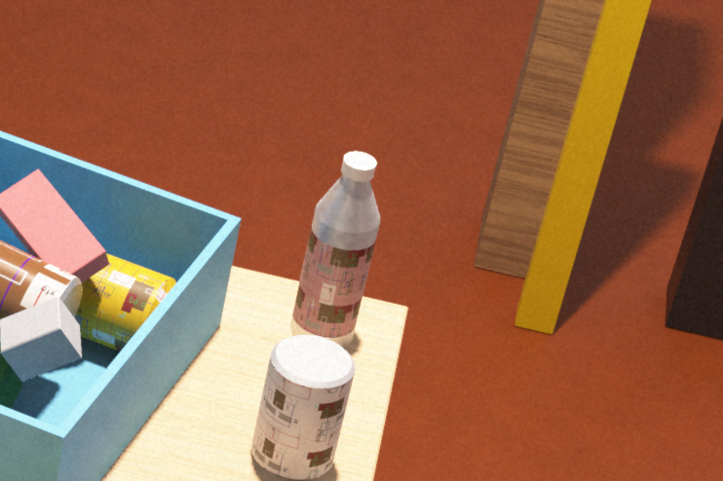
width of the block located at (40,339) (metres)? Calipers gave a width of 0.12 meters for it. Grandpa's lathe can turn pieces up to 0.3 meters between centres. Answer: 0.12 meters
